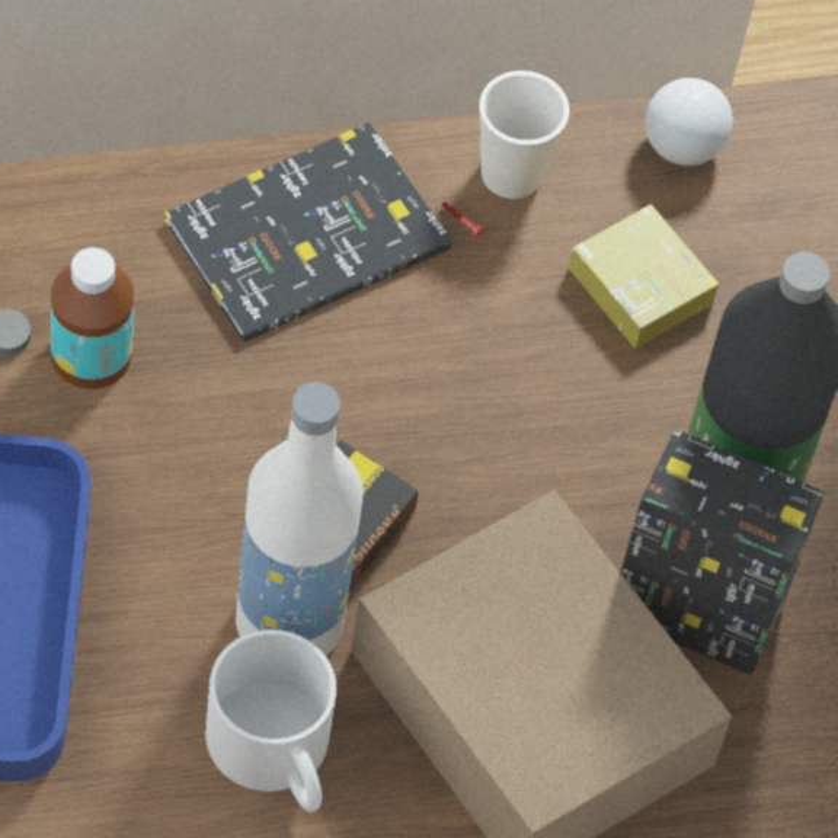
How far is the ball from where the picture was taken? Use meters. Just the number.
2.78
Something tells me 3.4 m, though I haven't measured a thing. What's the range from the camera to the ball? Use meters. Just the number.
2.78
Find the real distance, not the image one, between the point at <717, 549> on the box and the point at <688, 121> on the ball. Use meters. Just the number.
0.42
